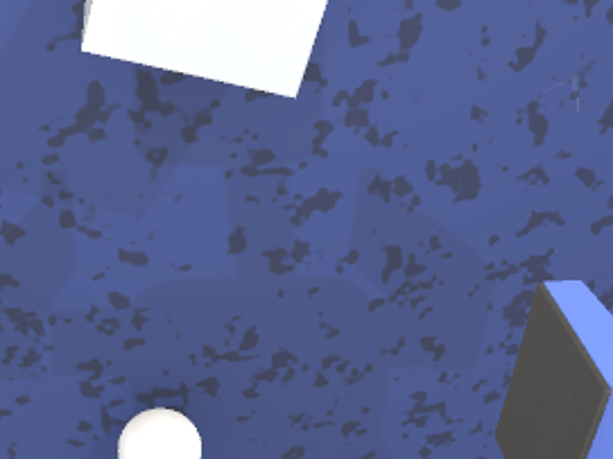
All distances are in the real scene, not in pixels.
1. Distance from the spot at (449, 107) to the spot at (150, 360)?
Approximately 5 inches.
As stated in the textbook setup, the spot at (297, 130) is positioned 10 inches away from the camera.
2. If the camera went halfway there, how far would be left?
5 inches.
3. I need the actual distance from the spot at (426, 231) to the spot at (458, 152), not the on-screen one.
Approximately 1 inch.
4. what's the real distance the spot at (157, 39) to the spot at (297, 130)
Approximately 2.8 inches.
